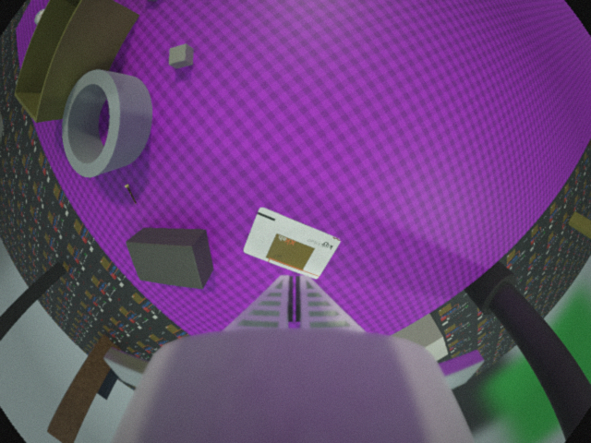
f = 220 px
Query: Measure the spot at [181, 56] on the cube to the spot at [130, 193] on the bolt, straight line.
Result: about 15.2 centimetres
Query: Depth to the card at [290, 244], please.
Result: about 21.5 centimetres
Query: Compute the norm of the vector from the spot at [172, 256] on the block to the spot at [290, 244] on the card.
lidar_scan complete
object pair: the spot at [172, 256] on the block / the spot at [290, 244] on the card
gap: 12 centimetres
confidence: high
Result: 12 centimetres
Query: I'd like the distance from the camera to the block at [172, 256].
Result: about 18.5 centimetres
